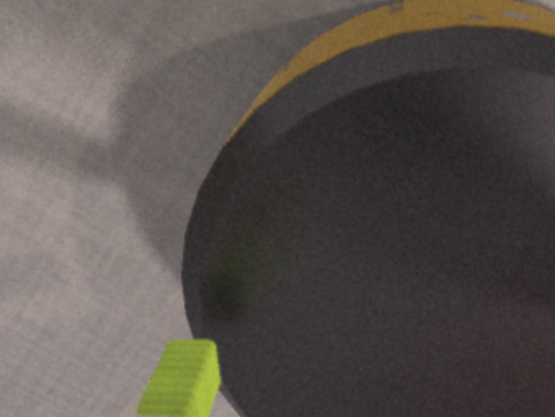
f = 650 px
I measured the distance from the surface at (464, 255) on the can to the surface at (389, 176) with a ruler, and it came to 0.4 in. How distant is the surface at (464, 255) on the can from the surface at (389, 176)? That's given as 0.4 in.
